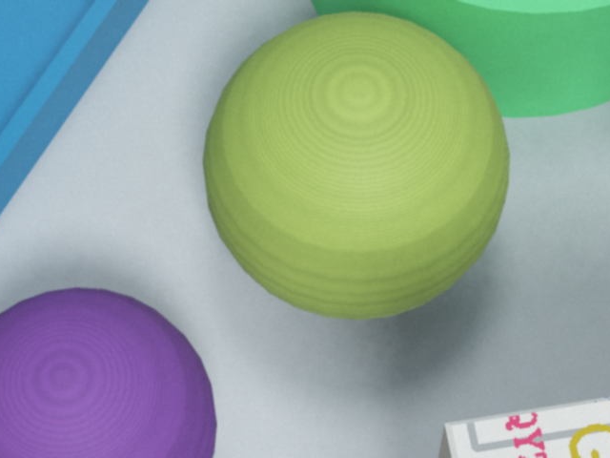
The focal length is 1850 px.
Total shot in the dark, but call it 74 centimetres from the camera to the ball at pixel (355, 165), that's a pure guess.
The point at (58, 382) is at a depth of 35.8 centimetres.
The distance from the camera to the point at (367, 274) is 38 centimetres.
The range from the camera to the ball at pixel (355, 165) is 37 centimetres.
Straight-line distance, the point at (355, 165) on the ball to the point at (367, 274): 2.4 centimetres.
